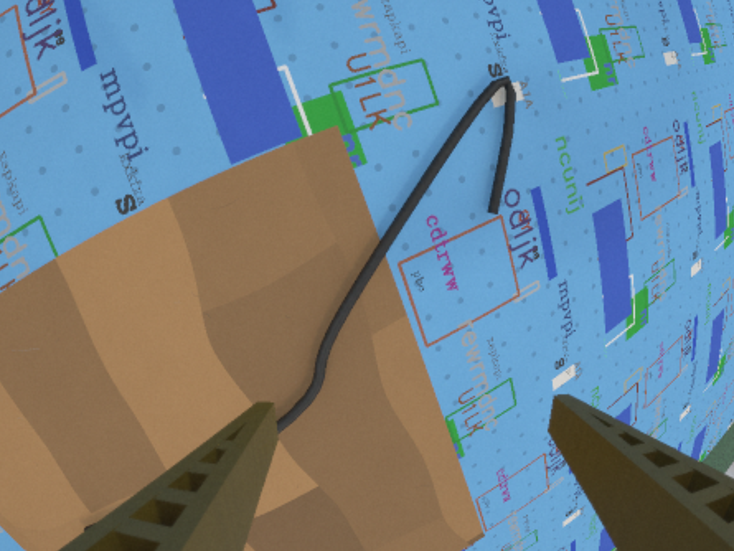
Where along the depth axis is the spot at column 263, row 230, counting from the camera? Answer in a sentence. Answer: The camera is separated from the spot at column 263, row 230 by 6.4 inches.
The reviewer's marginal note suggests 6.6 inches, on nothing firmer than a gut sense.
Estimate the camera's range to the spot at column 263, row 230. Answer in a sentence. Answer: The range from the camera to the spot at column 263, row 230 is 6.4 inches.
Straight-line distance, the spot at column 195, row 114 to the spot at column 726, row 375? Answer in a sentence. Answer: The Euclidean distance from the spot at column 195, row 114 to the spot at column 726, row 375 measures 23.3 inches.
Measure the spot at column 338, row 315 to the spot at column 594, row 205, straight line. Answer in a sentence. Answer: The 3D distance between the spot at column 338, row 315 and the spot at column 594, row 205 comes to 6.5 inches.
